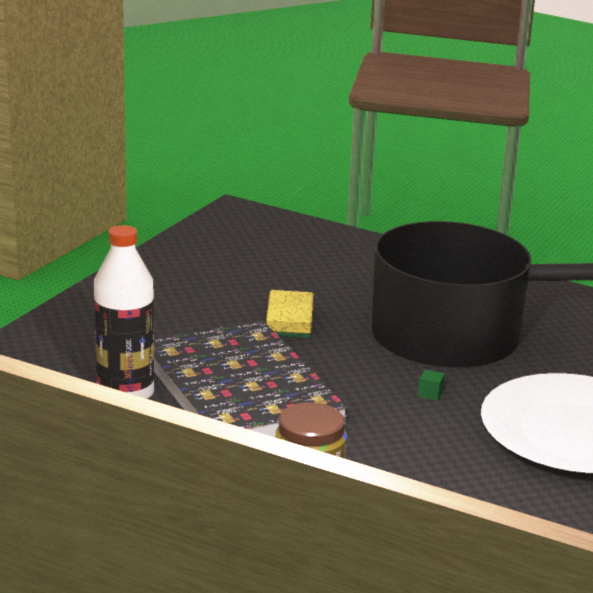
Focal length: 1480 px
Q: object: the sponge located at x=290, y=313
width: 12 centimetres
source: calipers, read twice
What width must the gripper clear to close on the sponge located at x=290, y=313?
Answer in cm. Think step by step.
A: Real size = 12.0 cm (given)
No estimate is needed, so the answer is 12.0 cm.
